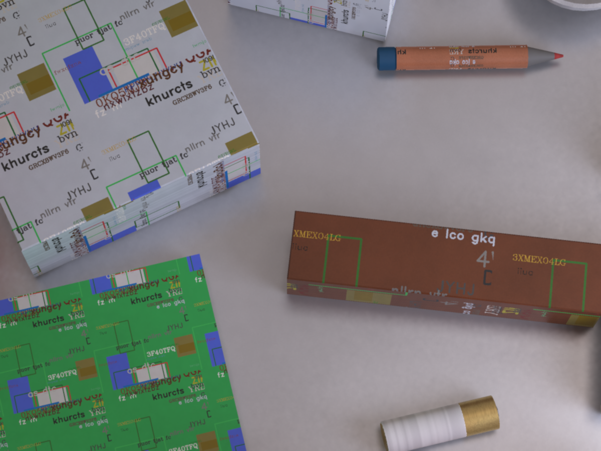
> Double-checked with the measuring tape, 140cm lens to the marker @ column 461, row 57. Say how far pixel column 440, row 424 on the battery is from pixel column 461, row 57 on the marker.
27.6cm
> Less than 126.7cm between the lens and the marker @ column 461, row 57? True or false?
false
